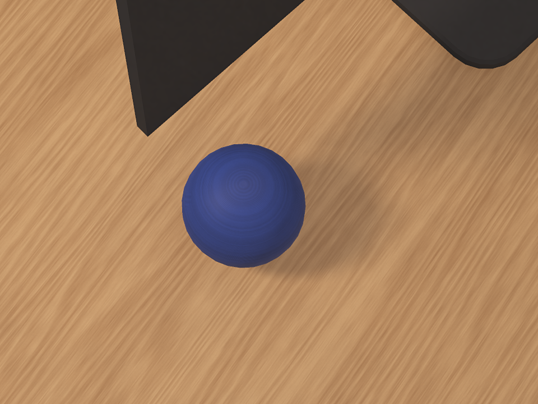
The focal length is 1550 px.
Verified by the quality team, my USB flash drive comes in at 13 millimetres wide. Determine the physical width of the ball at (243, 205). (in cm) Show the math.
Depth ≈ 82.2 cm
Endpoints: (199, 162), (286, 249)
Apparent size = sqrt((286 - 199)^2 + (249 - 162)^2) = 123 px
Physical size = depth * apparent size / focal length = 82.2 * 123 / 1550 = 6.5 cm
